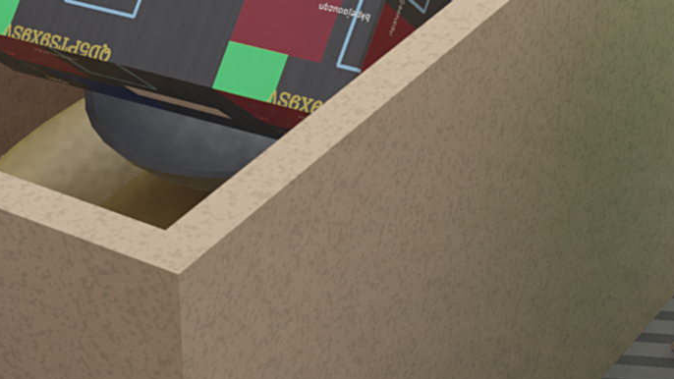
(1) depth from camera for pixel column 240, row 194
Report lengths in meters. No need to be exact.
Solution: 0.5 meters
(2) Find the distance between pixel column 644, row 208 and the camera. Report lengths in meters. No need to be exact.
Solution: 0.71 meters
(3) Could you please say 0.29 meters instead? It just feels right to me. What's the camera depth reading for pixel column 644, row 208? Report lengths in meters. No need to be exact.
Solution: 0.71 meters
